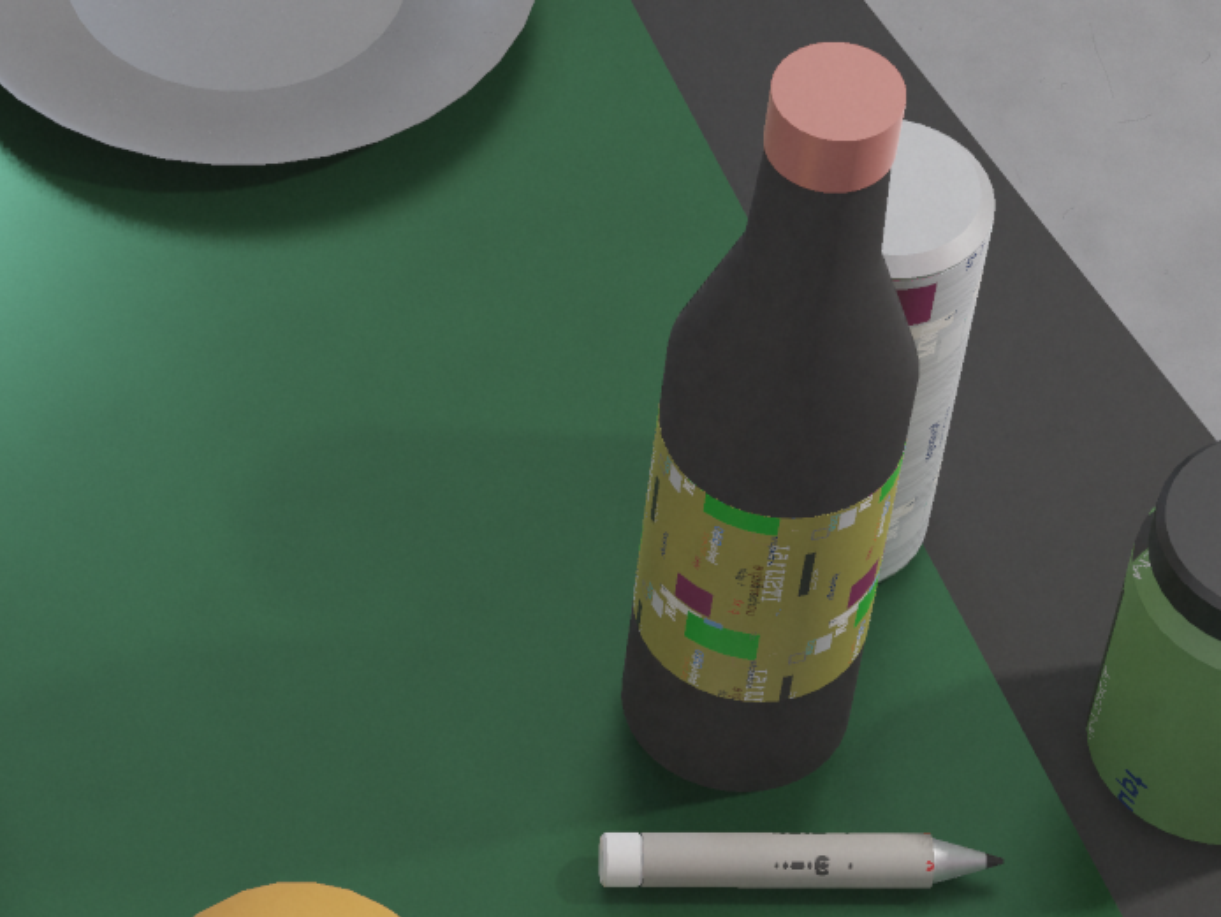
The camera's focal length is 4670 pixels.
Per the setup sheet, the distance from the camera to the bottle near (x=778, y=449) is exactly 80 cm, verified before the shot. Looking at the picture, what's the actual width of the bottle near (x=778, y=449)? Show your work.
Depth = 80.0 cm (given)
Edges: (661, 392), (904, 440)
Size in the image = sqrt((904 - 661)^2 + (440 - 392)^2) = 248 px
Physical size = depth * size in the image / focal length = 80.0 * 248 / 4670 = 4.2 cm
